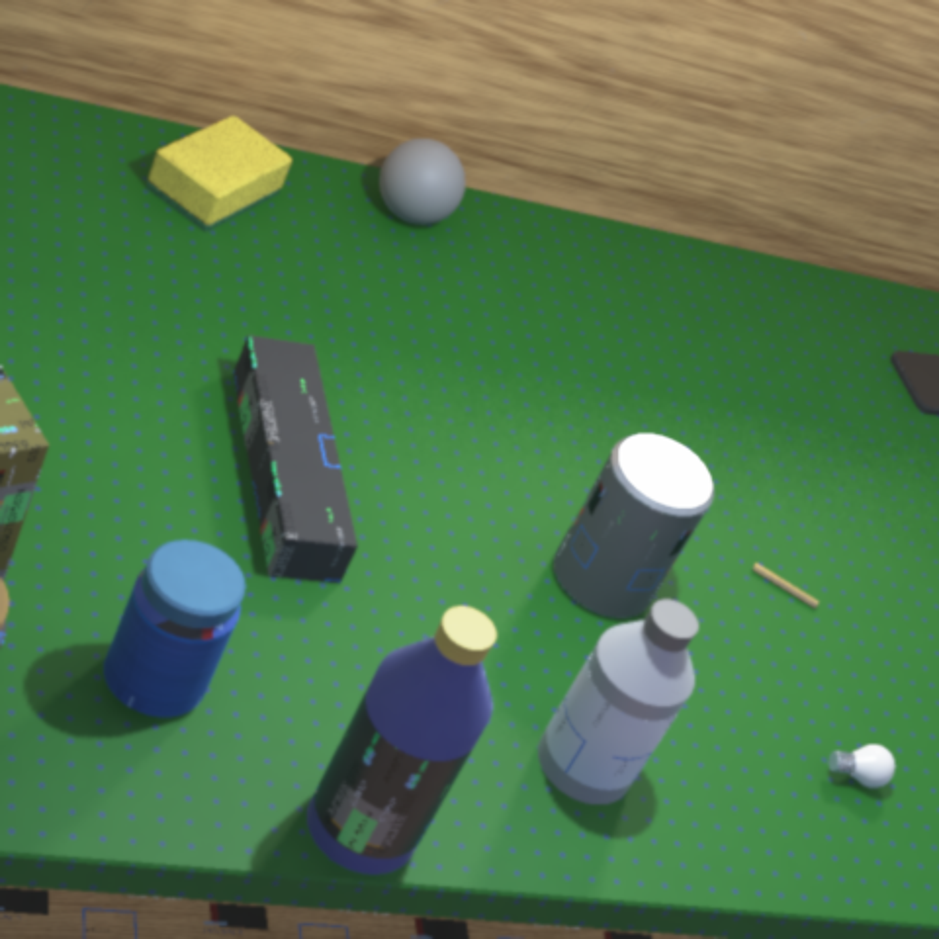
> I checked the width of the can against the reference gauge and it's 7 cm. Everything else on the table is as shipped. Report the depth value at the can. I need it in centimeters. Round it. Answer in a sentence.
The depth is 139 cm.
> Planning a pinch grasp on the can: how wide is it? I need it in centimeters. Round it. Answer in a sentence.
The answer is 7 cm.
